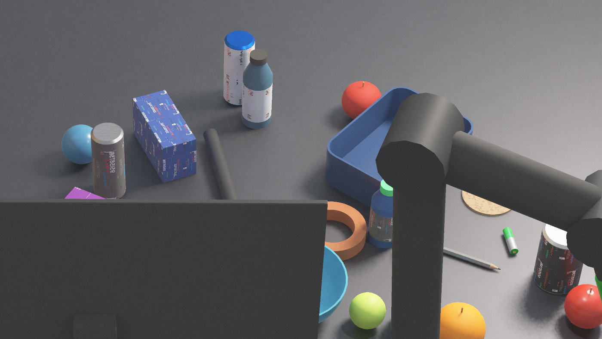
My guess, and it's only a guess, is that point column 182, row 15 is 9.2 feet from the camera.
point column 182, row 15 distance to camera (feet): 10.2
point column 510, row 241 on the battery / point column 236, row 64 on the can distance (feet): 1.9
